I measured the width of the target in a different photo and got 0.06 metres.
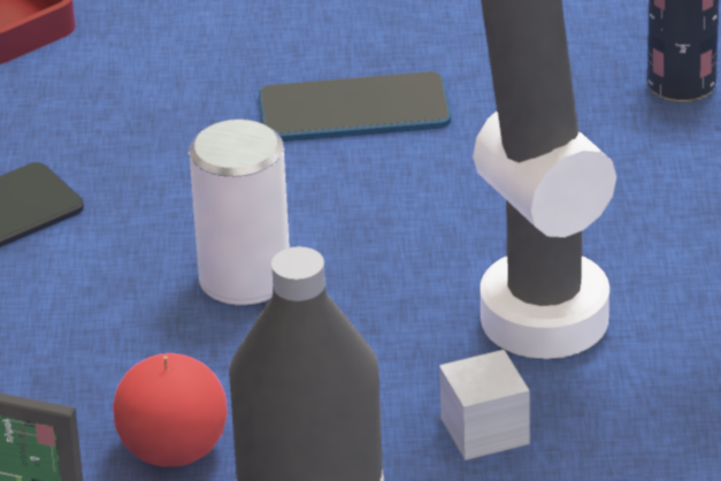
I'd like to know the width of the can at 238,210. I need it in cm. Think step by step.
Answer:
Distance from the camera ≈ 236.2 cm
Opposite edges: (194, 215), (287, 210)
Span in the image = √((287 − 194)² + (215 − 210)²) = 93 px
Focal length ≈ 3360 px
Physical span = distance from the camera × span in the image ÷ focal length = 236.2 × 93 ÷ 3360 = 6.5 cm
